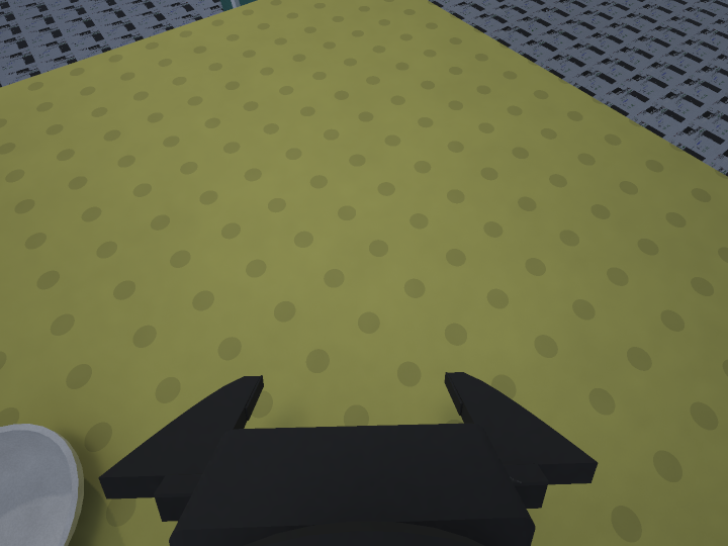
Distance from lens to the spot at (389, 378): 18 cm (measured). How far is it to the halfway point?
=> It works out to 9 cm.
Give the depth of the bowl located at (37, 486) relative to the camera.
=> The camera is 15.3 cm from the bowl located at (37, 486).
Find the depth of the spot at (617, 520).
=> That's 15 cm.
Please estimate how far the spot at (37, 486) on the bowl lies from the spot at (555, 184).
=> It comes to 40.4 cm.
